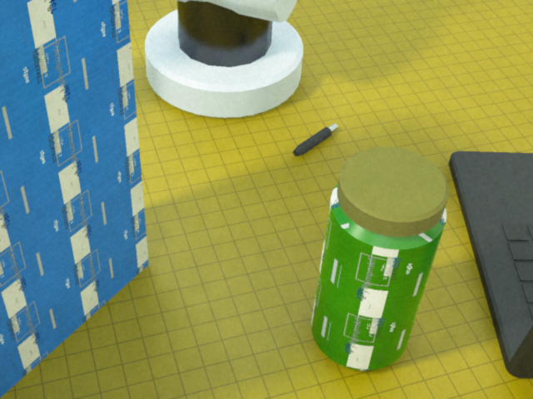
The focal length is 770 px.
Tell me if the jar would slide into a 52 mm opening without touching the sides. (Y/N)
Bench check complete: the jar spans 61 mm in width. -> N.
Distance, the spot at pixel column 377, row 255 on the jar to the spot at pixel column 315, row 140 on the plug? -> 243 mm.
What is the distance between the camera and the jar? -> 409 mm.
